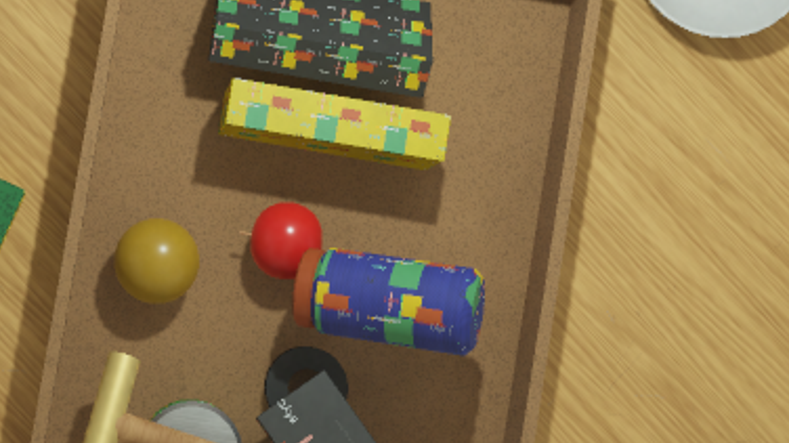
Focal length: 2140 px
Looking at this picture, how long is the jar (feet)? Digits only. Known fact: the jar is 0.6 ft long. 0.6
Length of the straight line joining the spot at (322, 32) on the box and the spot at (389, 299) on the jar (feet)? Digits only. 0.9
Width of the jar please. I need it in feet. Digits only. 0.3
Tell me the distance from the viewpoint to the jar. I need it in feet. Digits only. 6.8
